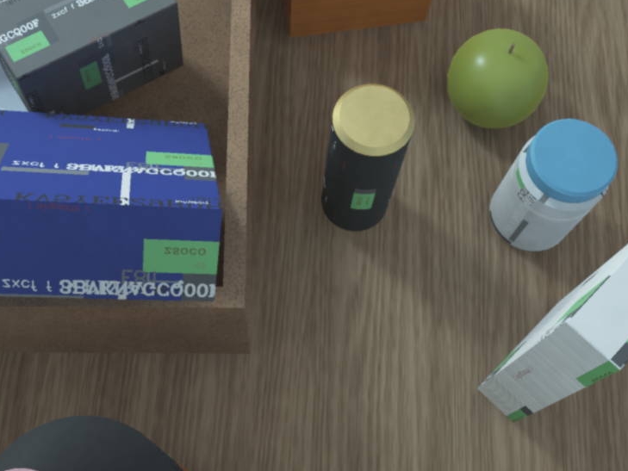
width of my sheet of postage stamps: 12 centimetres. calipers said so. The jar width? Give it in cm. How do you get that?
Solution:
Depth: about 53.3 cm
Edges: (520, 154), (584, 215)
Apparent span = sqrt((584 - 520)^2 + (215 - 154)^2) = 88 px
Focal length: about 770 px
Actual span = depth * apparent span / focal length = 53.3 * 88 / 770 = 6.1 cm
